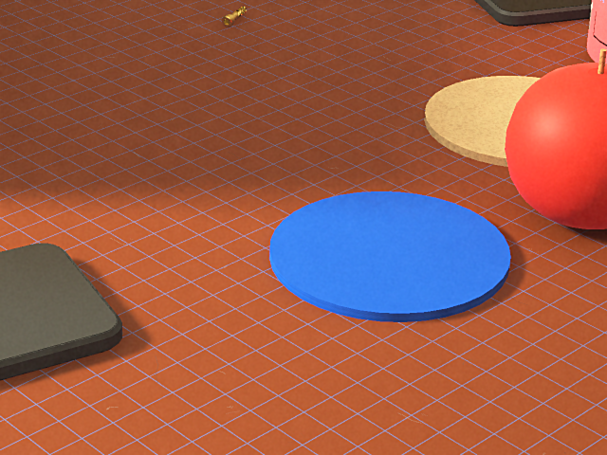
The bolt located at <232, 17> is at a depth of 86 centimeters.
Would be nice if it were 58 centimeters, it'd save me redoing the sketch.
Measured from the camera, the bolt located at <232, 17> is 86 centimeters away.
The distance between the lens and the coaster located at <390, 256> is 64 centimeters.
